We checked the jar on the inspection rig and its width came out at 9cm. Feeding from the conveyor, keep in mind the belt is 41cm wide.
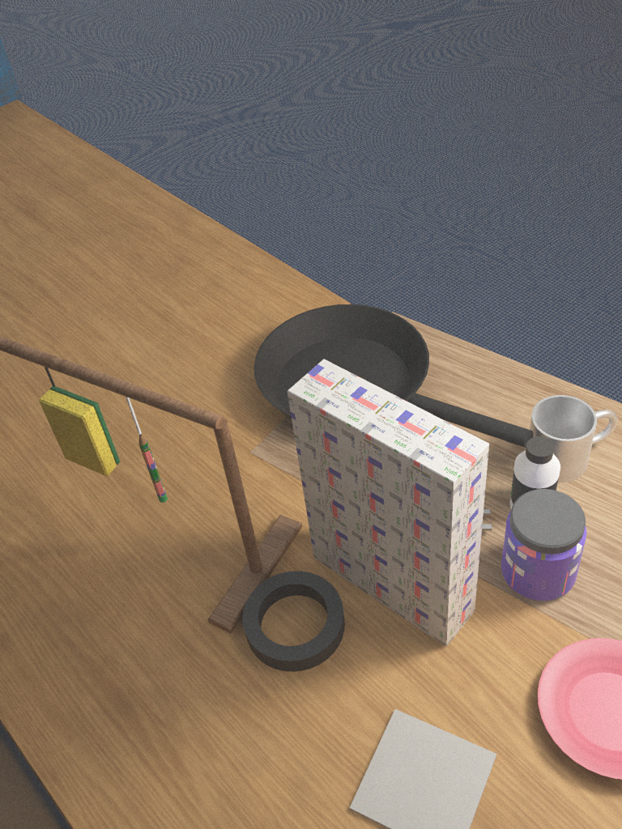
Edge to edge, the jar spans 9cm.
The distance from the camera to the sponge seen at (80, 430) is 105cm.
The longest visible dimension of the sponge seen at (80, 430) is 12cm.
